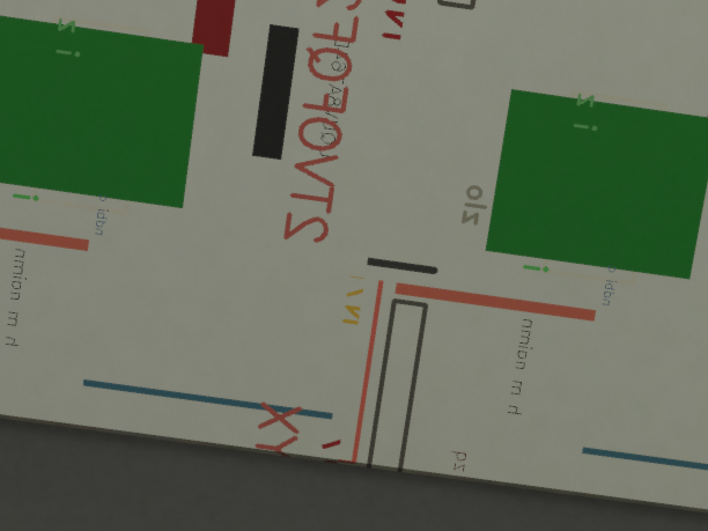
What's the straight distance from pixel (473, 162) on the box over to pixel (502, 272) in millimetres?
13
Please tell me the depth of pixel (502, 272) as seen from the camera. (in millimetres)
317
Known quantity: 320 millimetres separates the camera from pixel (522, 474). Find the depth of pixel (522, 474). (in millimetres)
320
